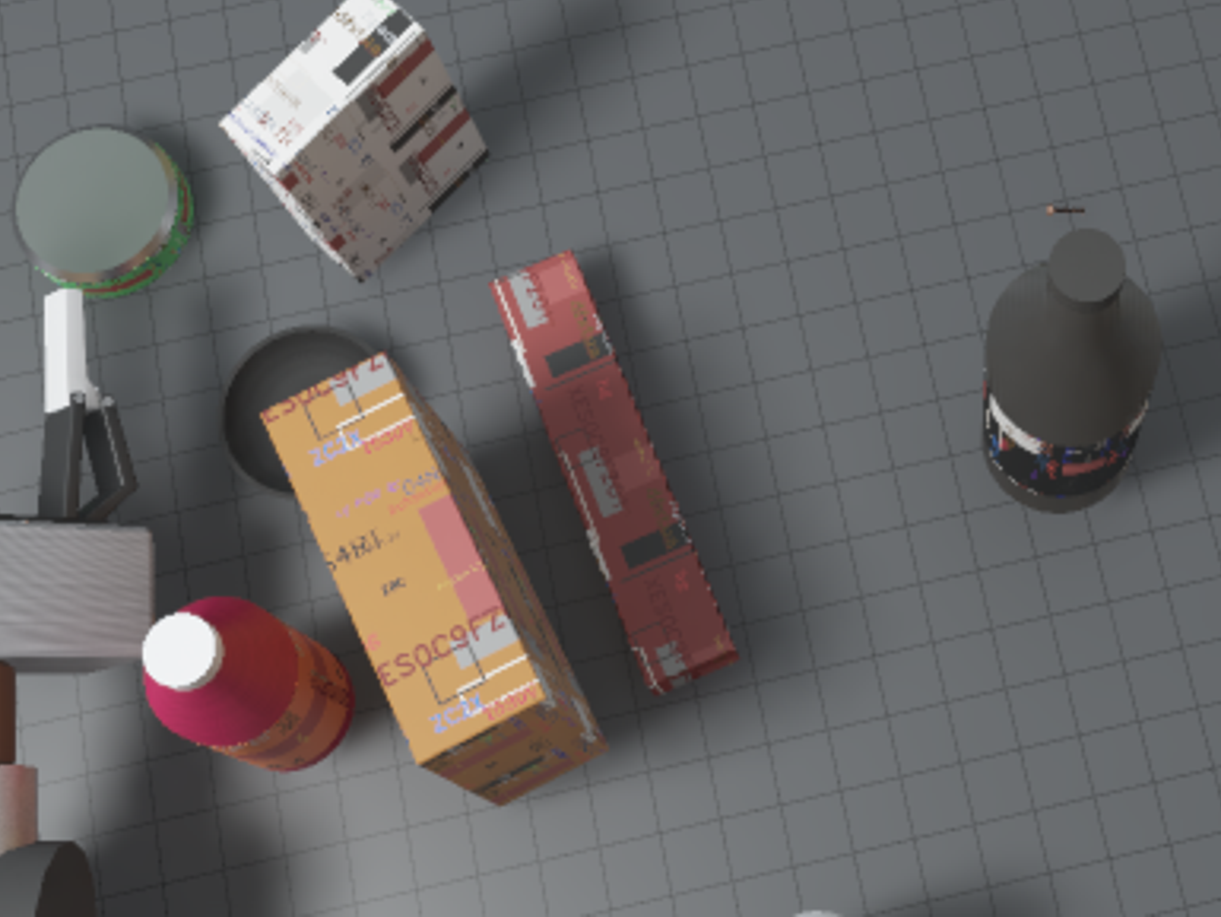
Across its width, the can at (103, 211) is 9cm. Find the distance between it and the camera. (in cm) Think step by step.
True size = 9.0 cm, as given
Endpoints: (41, 149), (164, 272)
Size in the image = √((164 - 41)² + (272 - 149)²) = 174 px
Focal length ≈ 2530 px
Depth = focal length · true size / size in the image = 2530 · 9.0 / 174 = 130.9 cm
